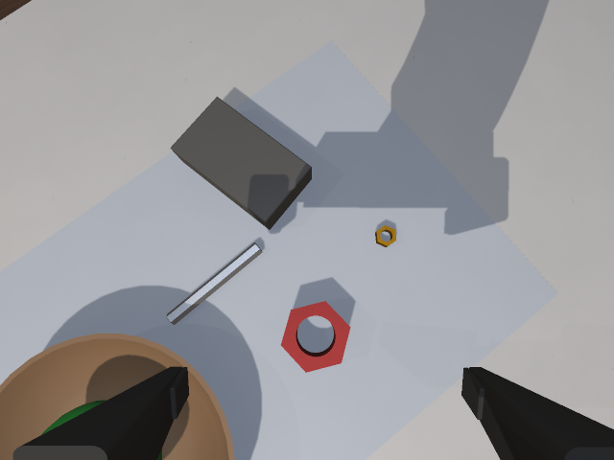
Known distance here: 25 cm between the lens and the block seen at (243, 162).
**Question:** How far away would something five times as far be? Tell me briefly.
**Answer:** That would be 125 cm.

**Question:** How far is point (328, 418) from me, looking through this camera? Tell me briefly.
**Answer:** Point (328, 418) sits 24.4 cm from the camera.

